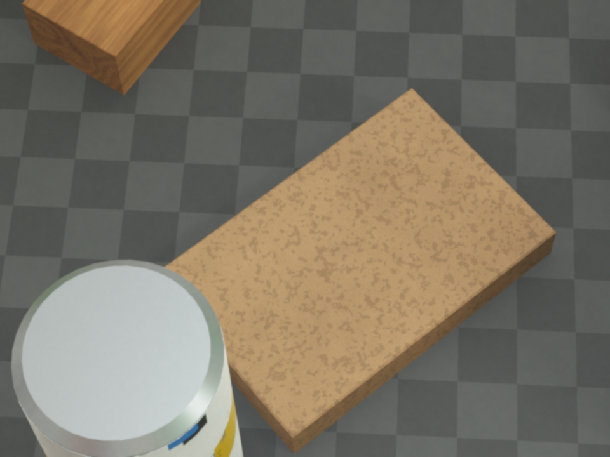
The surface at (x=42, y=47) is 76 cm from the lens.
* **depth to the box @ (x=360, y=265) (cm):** 68
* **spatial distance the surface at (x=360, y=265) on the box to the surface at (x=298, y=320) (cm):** 4
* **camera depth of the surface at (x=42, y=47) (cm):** 76
